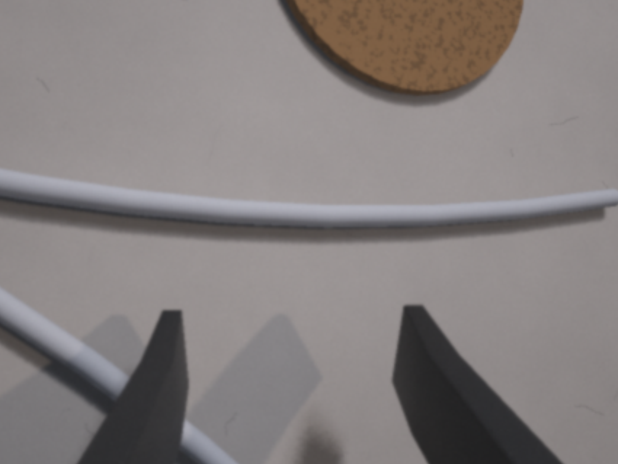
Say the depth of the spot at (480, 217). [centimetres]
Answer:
16.7 centimeters
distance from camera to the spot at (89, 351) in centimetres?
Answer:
11.6 centimeters
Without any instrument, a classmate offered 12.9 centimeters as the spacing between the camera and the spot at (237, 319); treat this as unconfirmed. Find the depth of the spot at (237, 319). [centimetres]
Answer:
13.7 centimeters
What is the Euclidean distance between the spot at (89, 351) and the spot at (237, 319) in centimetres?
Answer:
4 centimeters
